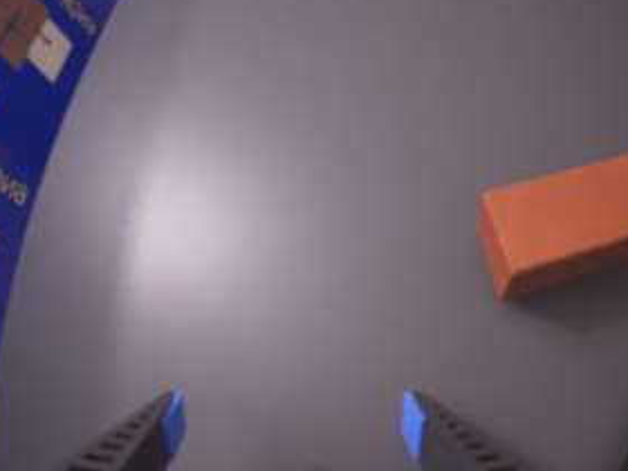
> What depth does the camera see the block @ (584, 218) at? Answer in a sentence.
I'd estimate 5.5 inches.
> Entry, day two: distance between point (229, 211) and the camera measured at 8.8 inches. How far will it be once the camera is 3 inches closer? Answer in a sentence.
That would be 5.8 inches.
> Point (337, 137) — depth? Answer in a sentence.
The depth is 8.8 inches.
